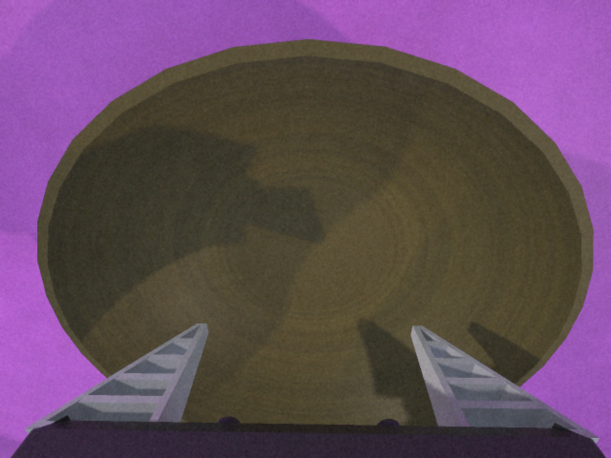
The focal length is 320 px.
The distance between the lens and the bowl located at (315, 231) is 0.14 metres.
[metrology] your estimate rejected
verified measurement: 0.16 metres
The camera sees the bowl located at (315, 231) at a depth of 0.16 metres.
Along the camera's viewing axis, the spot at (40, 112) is 0.14 metres out.
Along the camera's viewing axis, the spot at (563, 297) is 0.12 metres out.
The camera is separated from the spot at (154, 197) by 0.13 metres.
